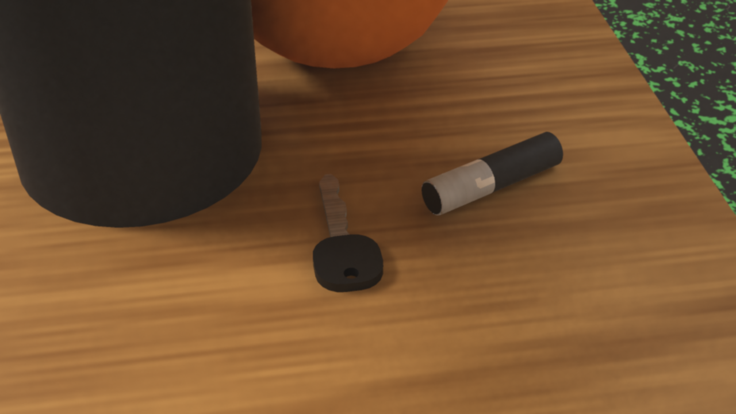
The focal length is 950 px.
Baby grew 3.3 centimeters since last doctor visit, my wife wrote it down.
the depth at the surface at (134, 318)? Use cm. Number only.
23.7

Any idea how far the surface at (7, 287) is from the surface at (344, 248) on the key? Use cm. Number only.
8.8

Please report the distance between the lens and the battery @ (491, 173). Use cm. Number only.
26.7

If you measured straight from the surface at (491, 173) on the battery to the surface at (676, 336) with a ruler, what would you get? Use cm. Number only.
6.7

